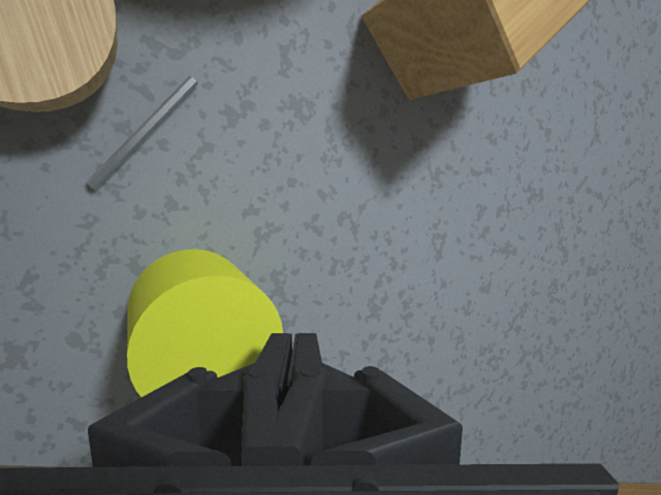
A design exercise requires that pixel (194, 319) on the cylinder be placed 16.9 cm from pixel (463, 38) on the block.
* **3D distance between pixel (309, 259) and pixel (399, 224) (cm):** 5.5
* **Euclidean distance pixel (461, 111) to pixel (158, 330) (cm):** 18.9
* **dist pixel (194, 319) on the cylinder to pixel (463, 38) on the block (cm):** 14.2
